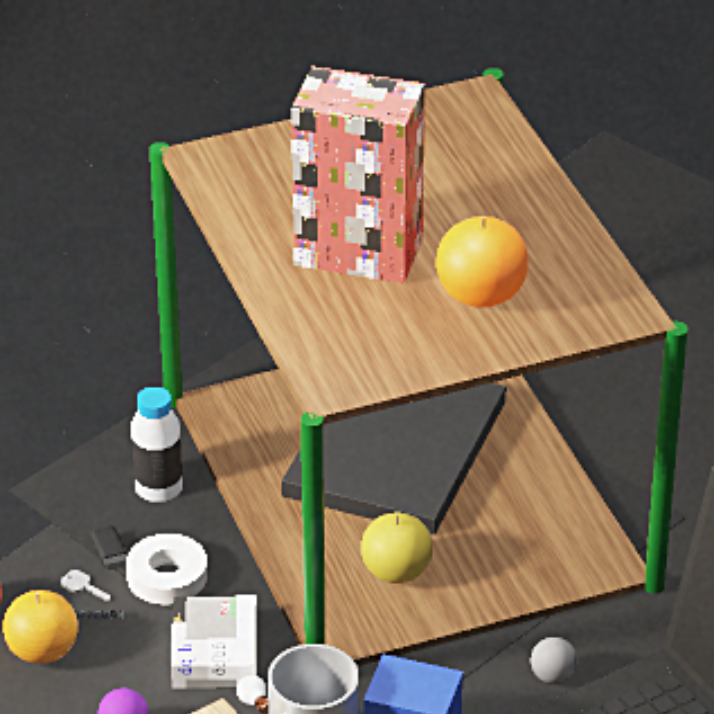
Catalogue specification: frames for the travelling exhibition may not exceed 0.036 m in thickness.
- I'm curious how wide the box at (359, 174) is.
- About 0.11 m.
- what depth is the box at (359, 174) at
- About 2.53 m.
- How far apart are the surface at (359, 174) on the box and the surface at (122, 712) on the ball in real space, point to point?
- About 0.49 m.
